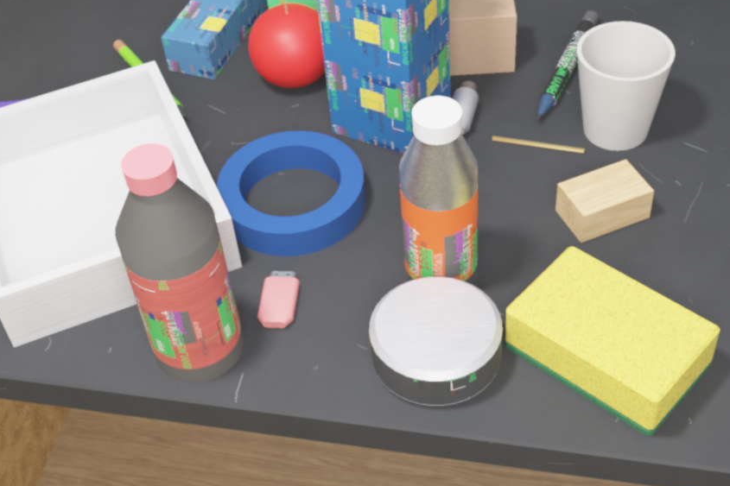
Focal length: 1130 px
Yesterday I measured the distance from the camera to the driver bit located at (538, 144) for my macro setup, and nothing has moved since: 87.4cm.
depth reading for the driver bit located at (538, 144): 87.4cm
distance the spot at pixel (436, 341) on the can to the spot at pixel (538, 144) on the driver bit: 23.2cm
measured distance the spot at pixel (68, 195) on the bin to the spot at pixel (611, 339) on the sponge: 42.9cm
